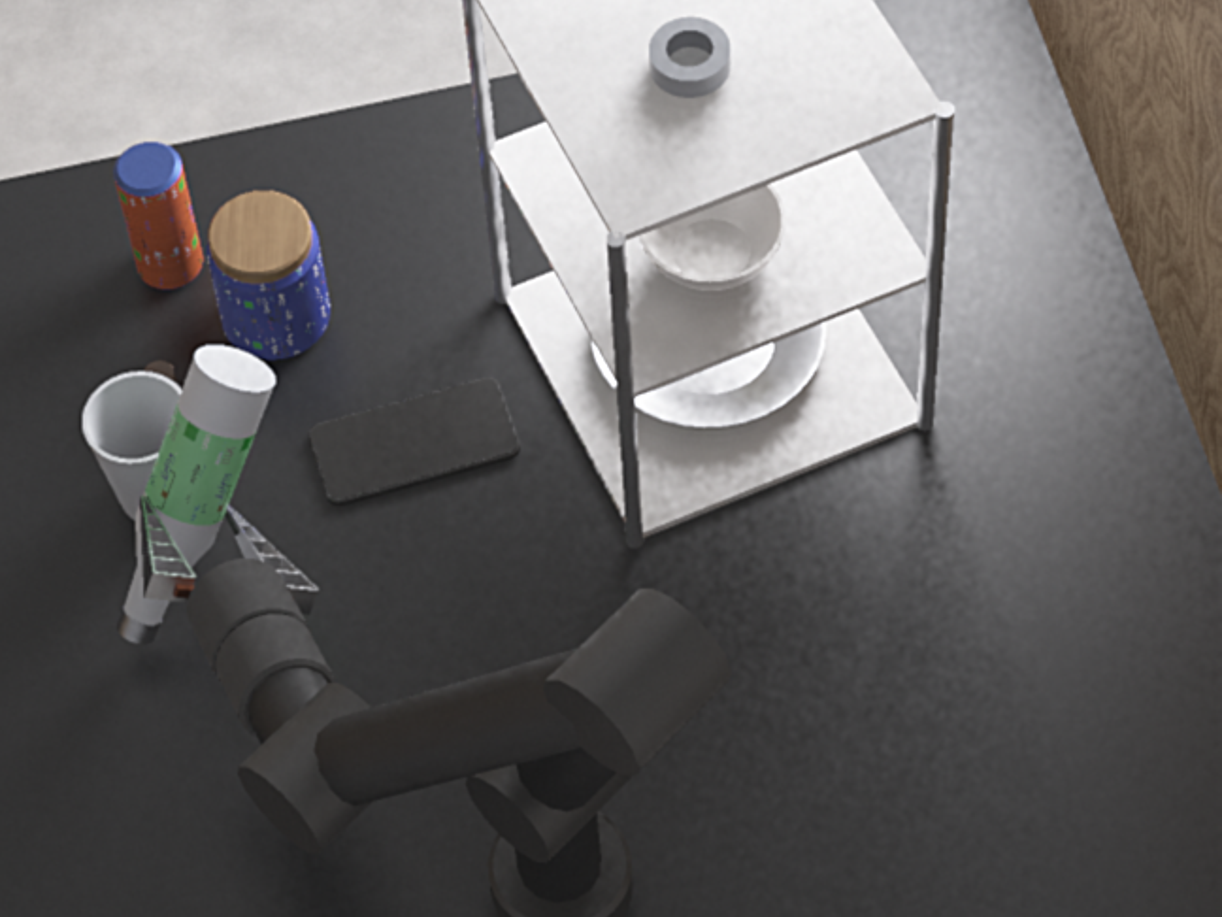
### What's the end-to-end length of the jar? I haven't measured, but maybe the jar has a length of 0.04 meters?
0.13 meters.

